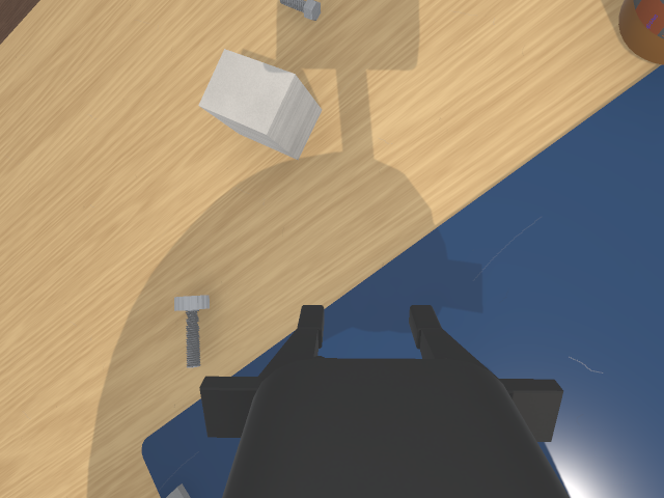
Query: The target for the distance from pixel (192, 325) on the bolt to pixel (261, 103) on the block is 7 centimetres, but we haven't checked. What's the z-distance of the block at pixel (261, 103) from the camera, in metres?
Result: 0.182 m
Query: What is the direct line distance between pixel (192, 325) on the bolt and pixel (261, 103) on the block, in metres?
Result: 0.127 m
